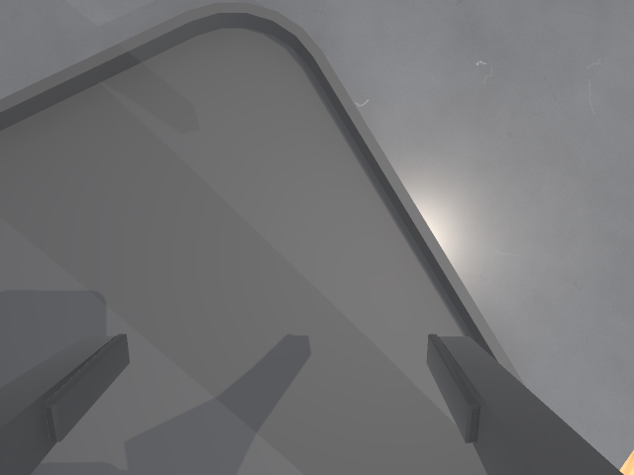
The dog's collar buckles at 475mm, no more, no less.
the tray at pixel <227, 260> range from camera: 167mm
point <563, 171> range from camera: 190mm
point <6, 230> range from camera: 160mm
